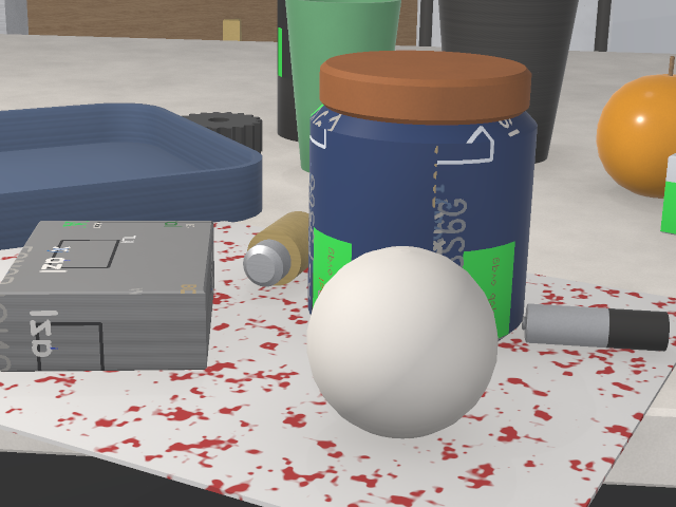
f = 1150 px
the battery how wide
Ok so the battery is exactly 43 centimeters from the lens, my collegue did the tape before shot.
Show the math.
Depth ≈ 43.0 cm (as stated)
Edge pixels: (594, 347), (597, 308)
Size in pixels = √((597 − 594)² + (347 − 308)²) = 39 px
Actual size = depth × size in pixels ÷ focal length = 43.0 × 39 ÷ 1150 = 1.5 cm
